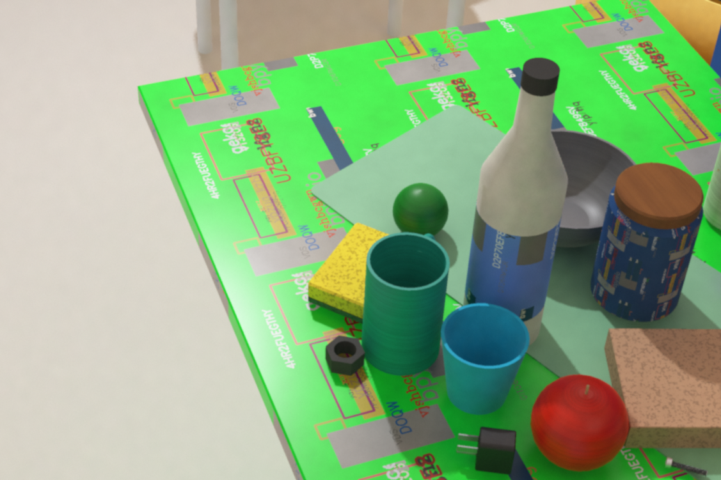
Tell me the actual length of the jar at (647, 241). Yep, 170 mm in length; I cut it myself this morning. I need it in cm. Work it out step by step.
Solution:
True size = 17.0 cm (given)
There's nothing to calculate: the length is 17.0 cm.
